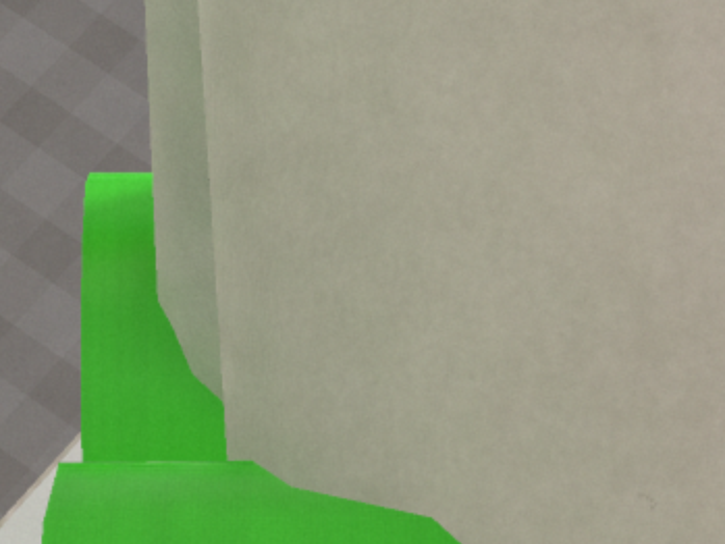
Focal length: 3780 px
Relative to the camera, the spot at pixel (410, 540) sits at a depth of 21.4 cm.
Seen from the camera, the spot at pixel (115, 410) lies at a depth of 66.2 cm.
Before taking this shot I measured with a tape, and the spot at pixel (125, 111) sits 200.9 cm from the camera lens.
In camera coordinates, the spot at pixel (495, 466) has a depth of 21.4 cm.
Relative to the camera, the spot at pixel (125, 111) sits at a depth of 200.9 cm.
